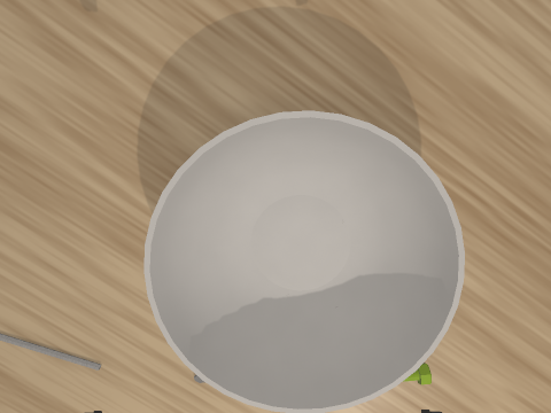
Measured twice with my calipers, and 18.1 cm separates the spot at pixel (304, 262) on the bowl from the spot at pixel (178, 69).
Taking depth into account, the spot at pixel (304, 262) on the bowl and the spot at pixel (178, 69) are 18.1 cm apart.
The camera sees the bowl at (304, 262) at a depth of 30 cm.
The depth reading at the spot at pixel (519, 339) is 31.2 cm.
